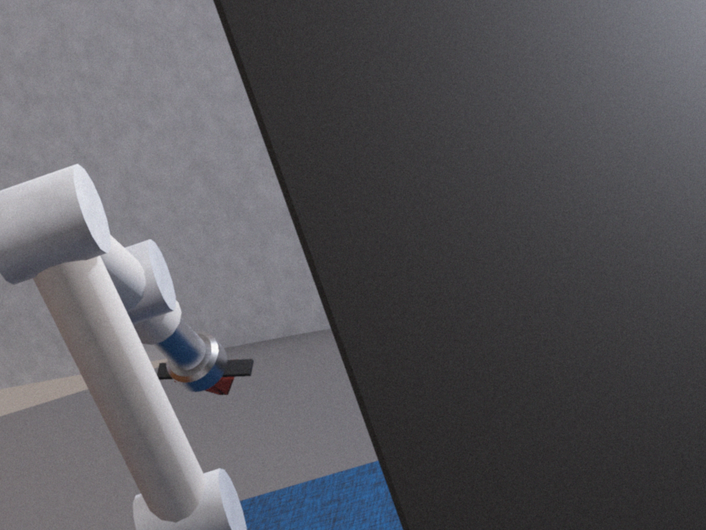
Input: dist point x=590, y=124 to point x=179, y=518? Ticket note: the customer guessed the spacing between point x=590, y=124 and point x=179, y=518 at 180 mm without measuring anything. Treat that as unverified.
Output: roughly 719 mm
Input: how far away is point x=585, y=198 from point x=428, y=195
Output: Approximately 83 mm.
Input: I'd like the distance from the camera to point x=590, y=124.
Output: Point x=590, y=124 sits about 807 mm away.
